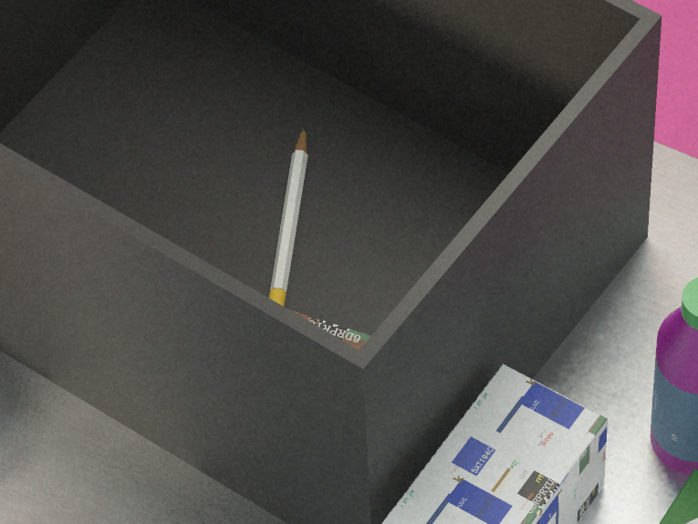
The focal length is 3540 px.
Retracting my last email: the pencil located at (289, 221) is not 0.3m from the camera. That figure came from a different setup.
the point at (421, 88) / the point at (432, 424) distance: 0.3m.
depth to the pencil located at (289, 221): 2.2m.
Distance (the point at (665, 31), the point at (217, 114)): 0.9m.
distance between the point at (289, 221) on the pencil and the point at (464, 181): 0.1m.
